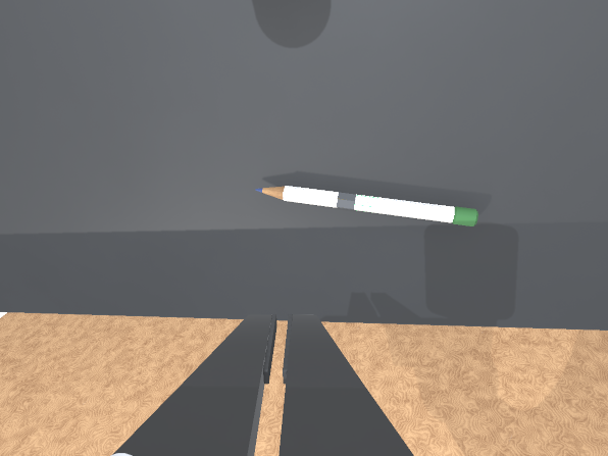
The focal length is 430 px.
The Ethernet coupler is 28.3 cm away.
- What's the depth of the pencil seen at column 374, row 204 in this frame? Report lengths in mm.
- 219 mm
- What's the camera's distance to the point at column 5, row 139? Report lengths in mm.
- 257 mm
